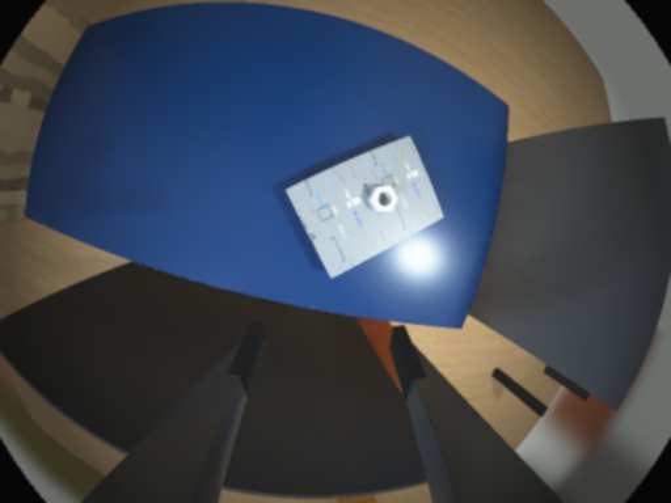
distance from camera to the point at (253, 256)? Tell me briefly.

Maybe 15.8 in.

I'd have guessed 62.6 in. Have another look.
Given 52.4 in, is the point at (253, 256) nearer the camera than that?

Yep

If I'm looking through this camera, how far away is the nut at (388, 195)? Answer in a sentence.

It's 14.9 in away.

